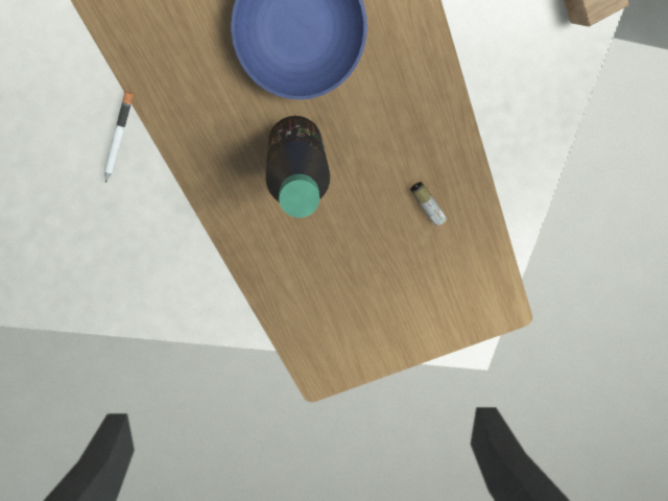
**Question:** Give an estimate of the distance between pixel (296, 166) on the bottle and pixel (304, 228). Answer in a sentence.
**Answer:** The straight-line distance between pixel (296, 166) on the bottle and pixel (304, 228) is 16.5 cm.

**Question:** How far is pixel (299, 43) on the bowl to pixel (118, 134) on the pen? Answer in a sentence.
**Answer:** The segment joining pixel (299, 43) on the bowl and pixel (118, 134) on the pen has a length of 18.9 cm.

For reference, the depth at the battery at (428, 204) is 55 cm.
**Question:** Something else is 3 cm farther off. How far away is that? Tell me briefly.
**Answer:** Going by the figure you gave, it's 58 cm.

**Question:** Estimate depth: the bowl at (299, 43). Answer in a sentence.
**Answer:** The camera is separated from the bowl at (299, 43) by 47.8 cm.

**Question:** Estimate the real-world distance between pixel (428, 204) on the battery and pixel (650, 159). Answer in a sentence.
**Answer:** The straight-line distance between pixel (428, 204) on the battery and pixel (650, 159) is 111.7 cm.

